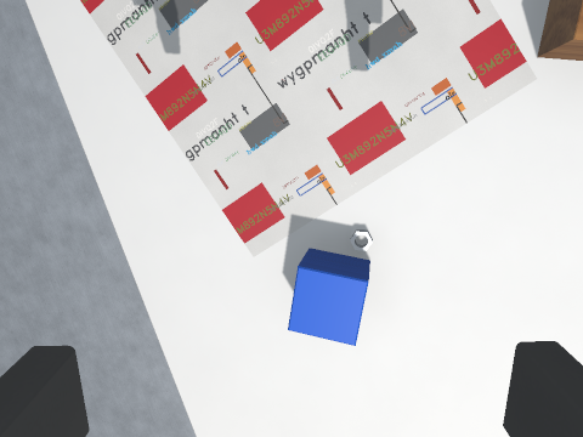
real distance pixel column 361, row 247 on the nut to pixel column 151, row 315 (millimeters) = 173
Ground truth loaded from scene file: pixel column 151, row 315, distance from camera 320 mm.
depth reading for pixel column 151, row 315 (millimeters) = 320
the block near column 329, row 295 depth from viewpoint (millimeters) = 242
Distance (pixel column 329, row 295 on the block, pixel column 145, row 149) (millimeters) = 166
